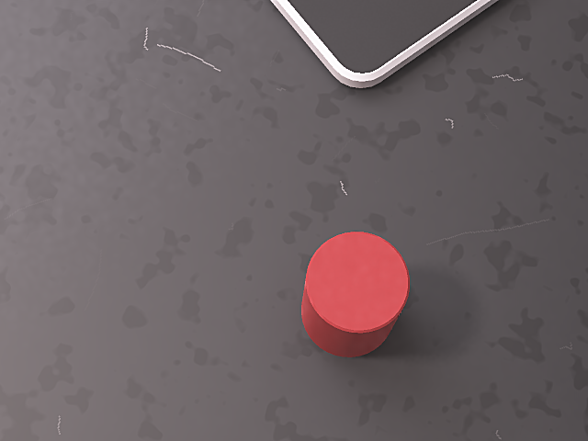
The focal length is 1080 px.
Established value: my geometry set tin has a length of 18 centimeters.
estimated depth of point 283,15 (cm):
34.7
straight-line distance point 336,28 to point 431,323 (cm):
9.7
